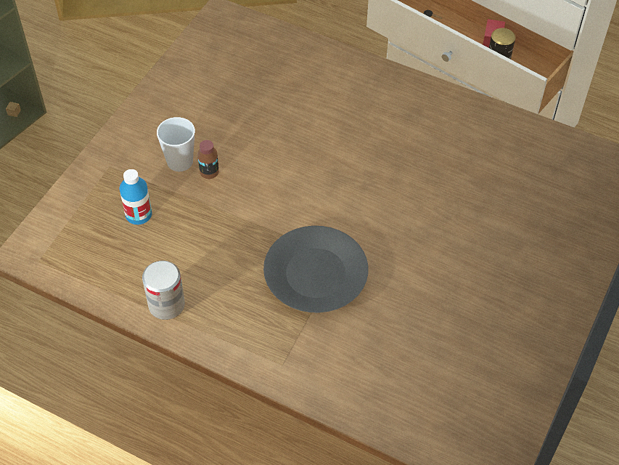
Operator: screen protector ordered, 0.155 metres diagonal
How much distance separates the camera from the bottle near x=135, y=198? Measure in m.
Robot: 2.19 metres
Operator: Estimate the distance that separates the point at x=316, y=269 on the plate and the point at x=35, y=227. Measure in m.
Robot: 0.61 metres
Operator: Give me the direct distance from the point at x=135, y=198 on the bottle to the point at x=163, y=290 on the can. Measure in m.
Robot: 0.25 metres
